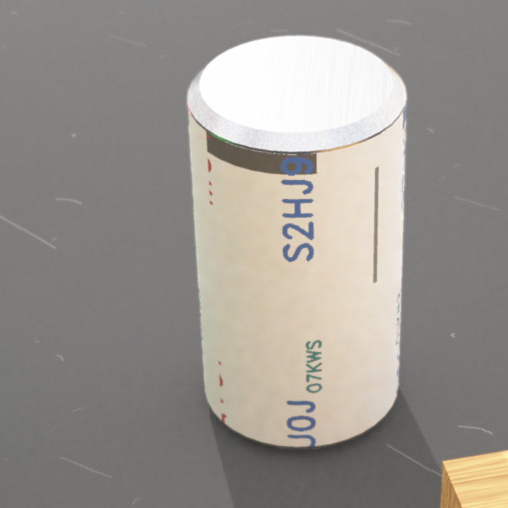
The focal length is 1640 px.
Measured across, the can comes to 6.4 cm.
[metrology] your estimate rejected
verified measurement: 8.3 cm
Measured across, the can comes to 8.3 cm.
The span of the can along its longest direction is 17.1 cm.
